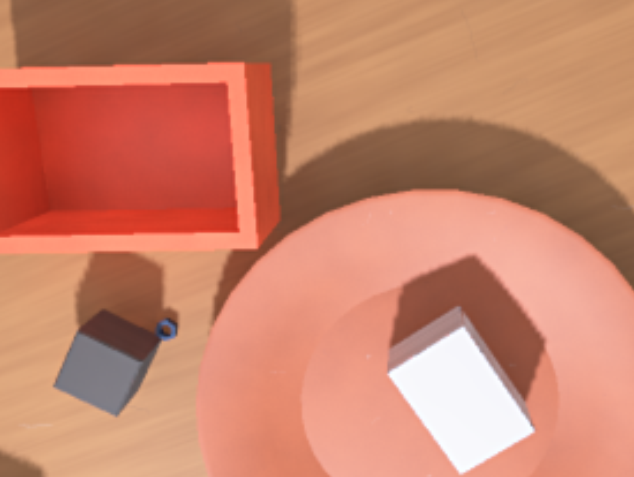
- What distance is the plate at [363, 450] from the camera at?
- Roughly 39.1 cm from the viewpoint.
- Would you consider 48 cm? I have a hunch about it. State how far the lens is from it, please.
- 39.1 cm or so.
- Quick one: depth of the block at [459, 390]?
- Estimated at 34.5 cm.
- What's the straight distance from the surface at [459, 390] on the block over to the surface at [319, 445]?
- Roughly 8.9 cm.
